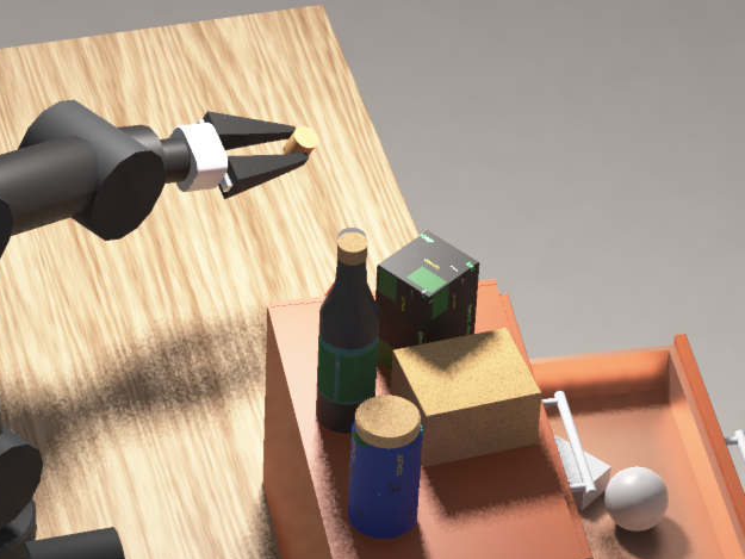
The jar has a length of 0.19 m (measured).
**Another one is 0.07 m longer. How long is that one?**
It works out to 0.26 m.

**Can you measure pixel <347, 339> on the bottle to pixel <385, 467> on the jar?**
0.21 m

